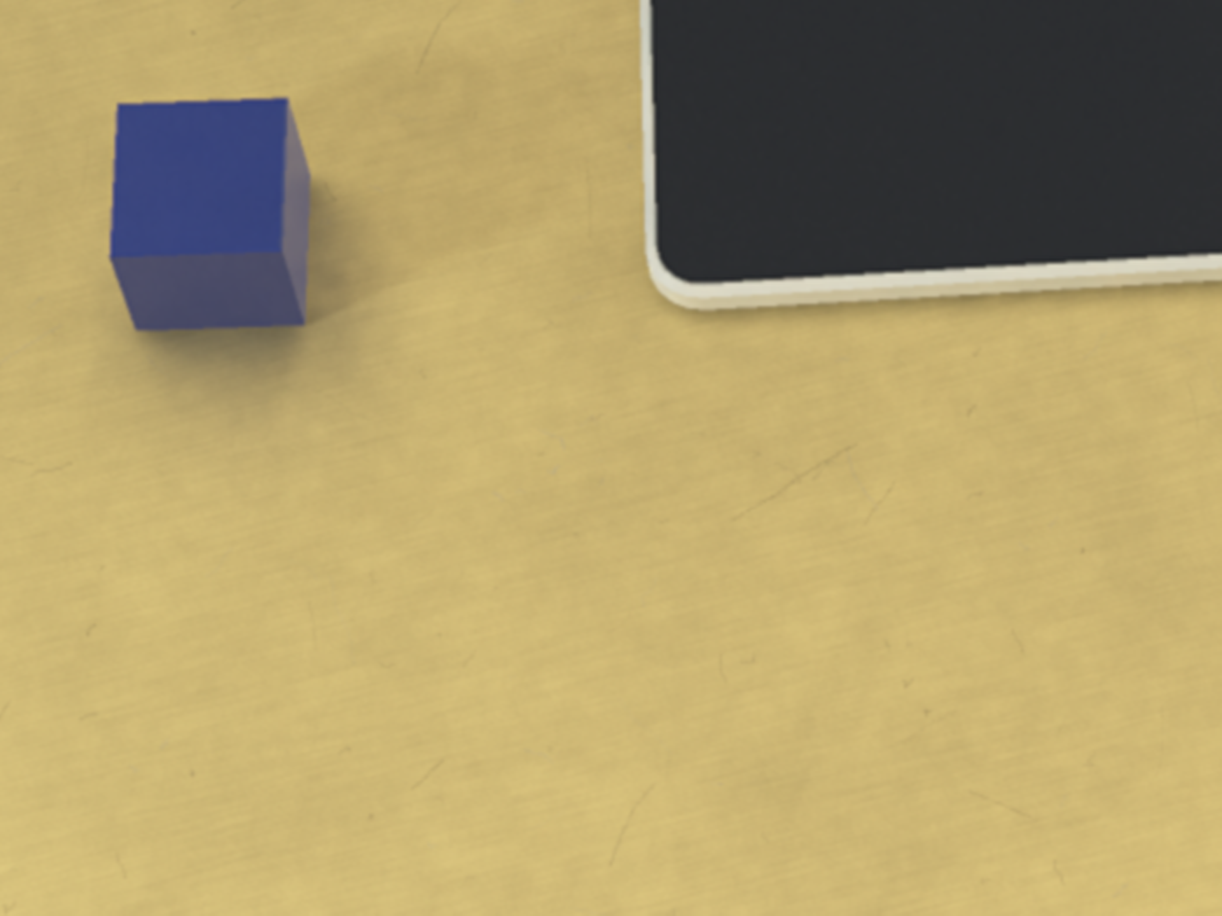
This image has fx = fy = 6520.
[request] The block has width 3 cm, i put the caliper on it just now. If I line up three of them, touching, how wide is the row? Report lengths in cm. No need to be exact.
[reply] 9 cm
